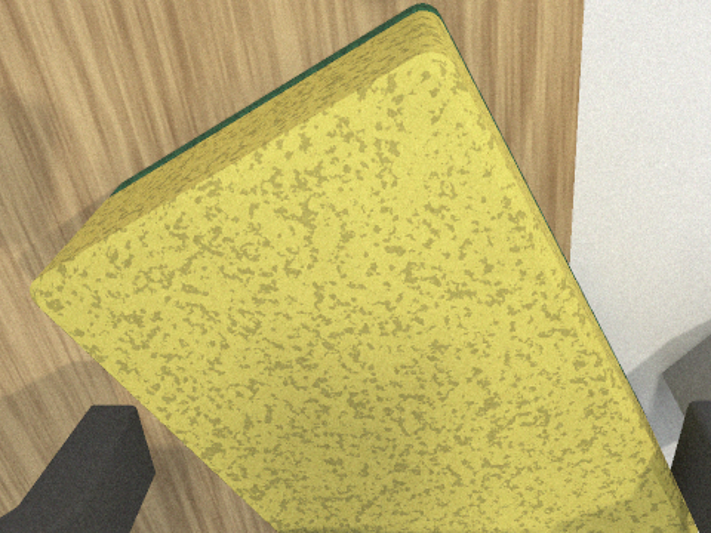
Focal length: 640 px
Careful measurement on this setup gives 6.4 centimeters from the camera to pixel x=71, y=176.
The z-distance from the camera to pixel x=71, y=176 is 6.4 centimeters.
